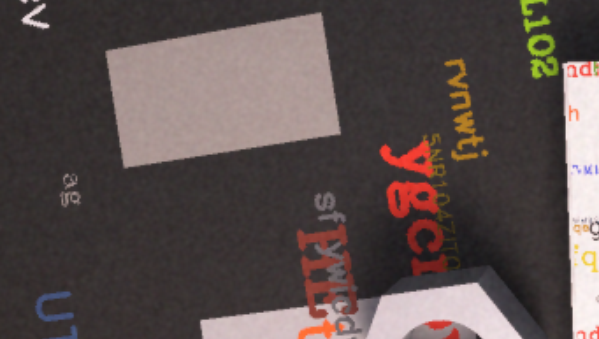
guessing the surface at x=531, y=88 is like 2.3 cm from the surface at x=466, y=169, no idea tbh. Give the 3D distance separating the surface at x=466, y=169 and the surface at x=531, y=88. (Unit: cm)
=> 2.5 cm
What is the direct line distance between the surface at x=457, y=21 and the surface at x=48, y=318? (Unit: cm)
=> 13.3 cm
